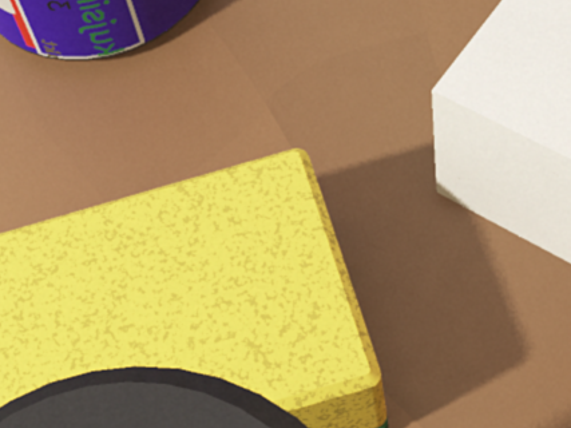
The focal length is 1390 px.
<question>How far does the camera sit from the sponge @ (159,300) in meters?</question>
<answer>0.285</answer>
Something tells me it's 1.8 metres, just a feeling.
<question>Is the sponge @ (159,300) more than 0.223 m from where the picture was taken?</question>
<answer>yes</answer>
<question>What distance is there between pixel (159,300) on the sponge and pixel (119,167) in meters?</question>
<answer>0.064</answer>
